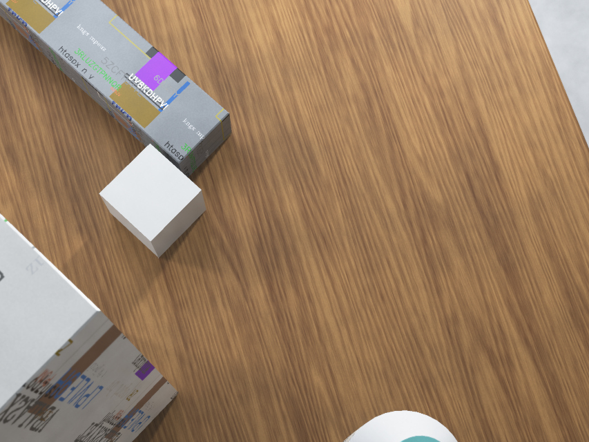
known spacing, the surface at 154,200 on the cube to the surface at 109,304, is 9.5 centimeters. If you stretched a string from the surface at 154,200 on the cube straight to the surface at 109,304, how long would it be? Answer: 9.5 centimeters
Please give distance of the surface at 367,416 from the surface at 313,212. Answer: 16.4 centimeters
